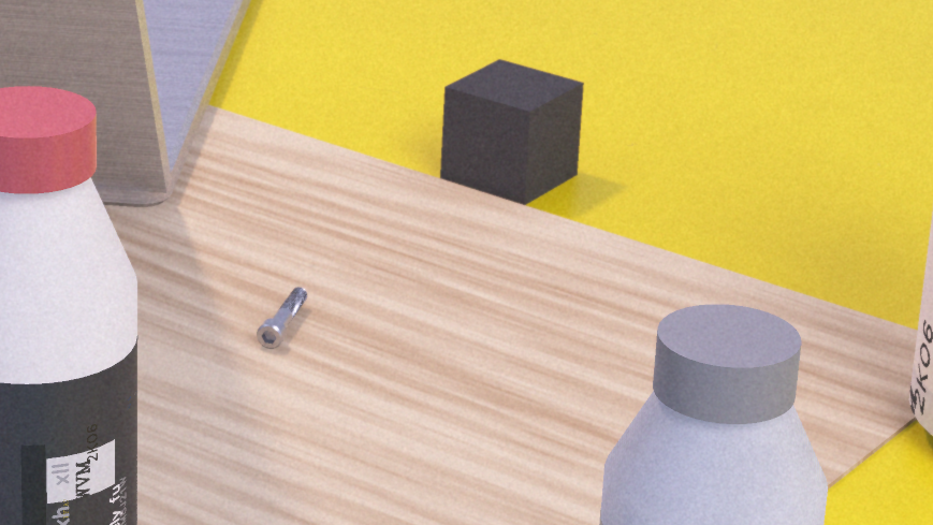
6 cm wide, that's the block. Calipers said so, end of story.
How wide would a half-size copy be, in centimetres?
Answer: 3 cm
